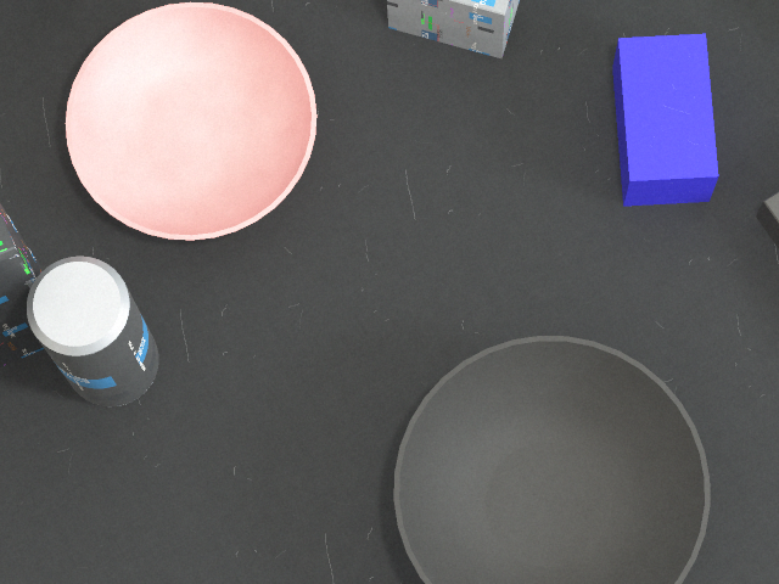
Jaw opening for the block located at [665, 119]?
53 millimeters
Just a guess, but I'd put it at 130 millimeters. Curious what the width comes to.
53 millimeters
